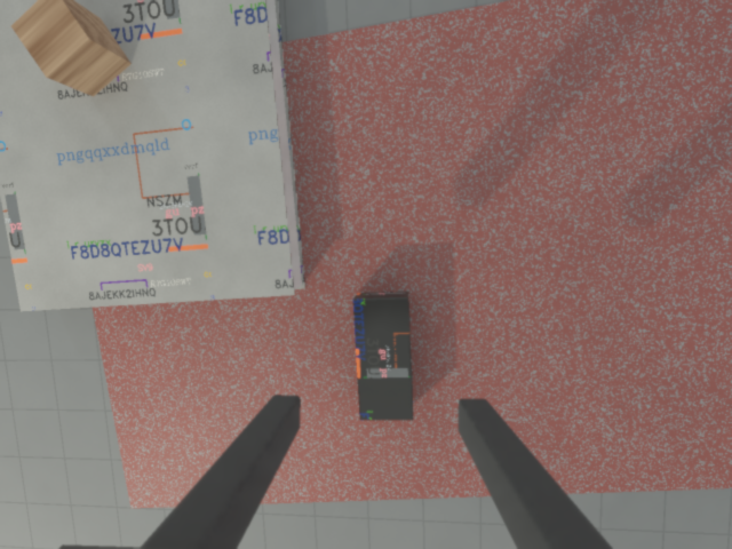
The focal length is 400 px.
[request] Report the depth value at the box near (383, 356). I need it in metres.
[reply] 0.202 metres
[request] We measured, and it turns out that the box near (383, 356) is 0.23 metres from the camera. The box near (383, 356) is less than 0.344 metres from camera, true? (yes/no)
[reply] Yes
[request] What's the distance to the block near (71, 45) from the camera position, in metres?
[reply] 0.197 metres
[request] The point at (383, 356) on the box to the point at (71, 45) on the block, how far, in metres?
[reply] 0.226 metres
